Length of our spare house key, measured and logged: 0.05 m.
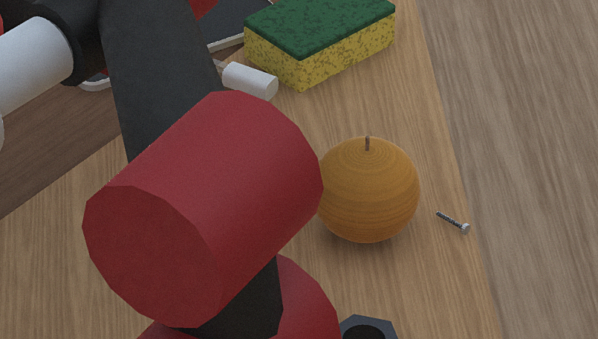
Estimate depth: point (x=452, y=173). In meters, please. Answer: 1.32 m
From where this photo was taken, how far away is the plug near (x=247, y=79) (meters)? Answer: 1.38 m
